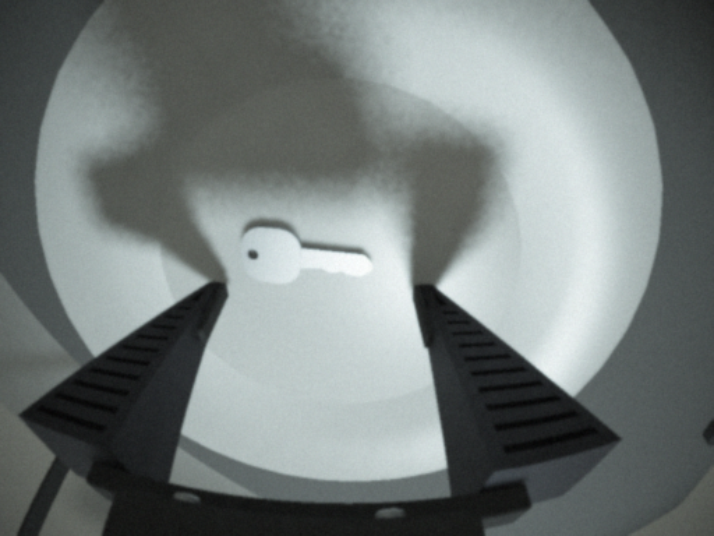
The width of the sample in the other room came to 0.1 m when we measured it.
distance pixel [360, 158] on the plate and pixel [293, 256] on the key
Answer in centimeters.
Approximately 3.8cm
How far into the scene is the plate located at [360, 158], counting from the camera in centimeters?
Approximately 9.7cm
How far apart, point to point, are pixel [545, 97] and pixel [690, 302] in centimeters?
Approximately 15.9cm
